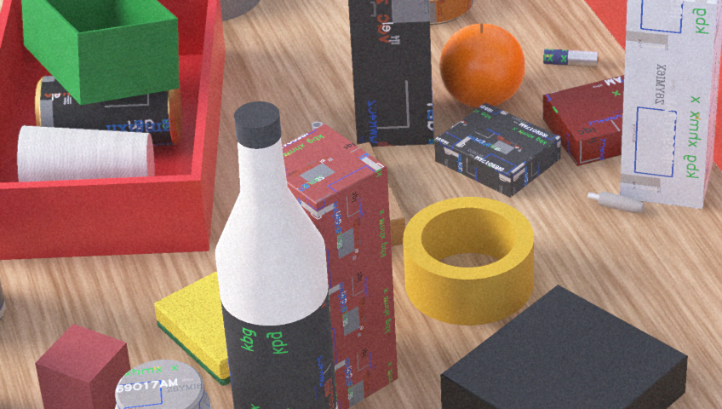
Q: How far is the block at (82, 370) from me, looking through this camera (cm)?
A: 151
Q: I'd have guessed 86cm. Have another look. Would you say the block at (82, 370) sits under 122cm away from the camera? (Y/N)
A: N
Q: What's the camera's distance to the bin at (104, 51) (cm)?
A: 171
